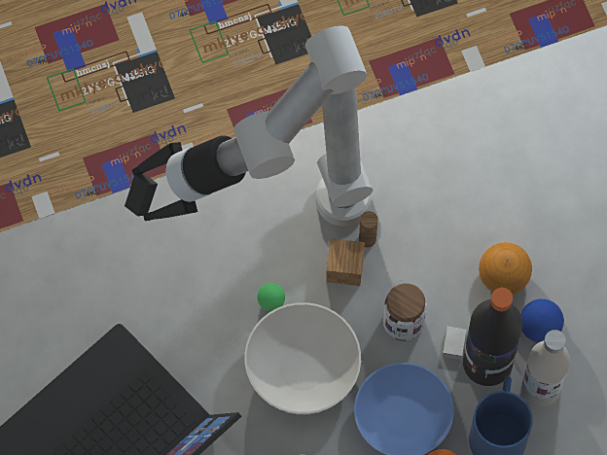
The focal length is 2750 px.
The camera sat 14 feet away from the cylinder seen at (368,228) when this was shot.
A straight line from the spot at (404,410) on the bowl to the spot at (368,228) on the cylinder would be 1 foot long.
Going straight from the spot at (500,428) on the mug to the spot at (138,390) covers 2 feet.
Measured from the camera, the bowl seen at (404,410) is 14 feet away.
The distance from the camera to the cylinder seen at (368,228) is 14 feet.
